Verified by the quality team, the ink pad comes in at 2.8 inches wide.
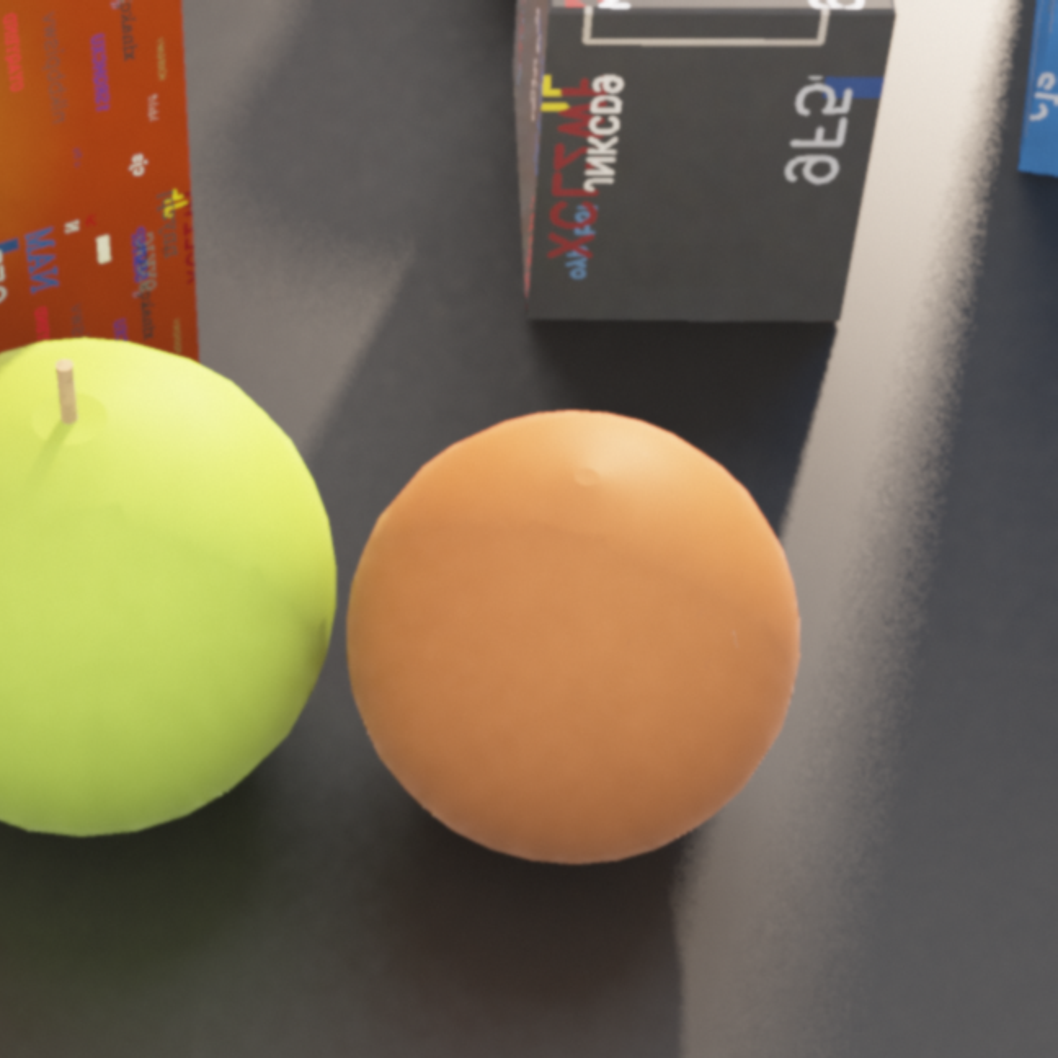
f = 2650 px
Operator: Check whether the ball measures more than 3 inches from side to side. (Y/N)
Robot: N
